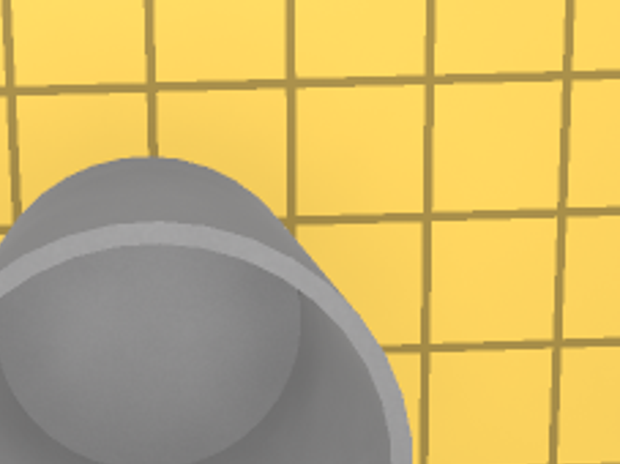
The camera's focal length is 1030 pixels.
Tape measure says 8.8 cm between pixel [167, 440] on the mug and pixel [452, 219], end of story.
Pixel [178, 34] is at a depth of 23.9 cm.
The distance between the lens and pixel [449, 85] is 25.2 cm.
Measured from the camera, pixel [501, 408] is 26.9 cm away.
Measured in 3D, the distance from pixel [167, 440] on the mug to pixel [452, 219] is 8.8 cm.
